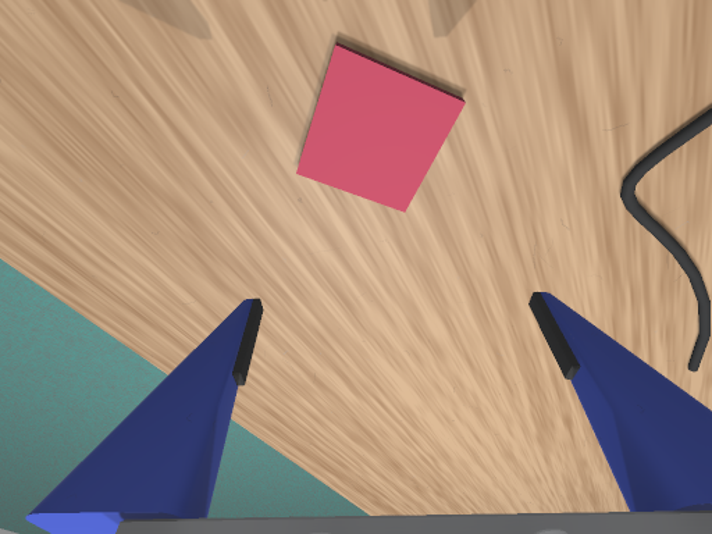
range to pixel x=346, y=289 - 10.4 inches.
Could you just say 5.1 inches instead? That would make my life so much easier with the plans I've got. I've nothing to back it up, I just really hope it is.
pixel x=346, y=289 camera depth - 10.4 inches.
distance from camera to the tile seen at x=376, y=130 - 7.2 inches.
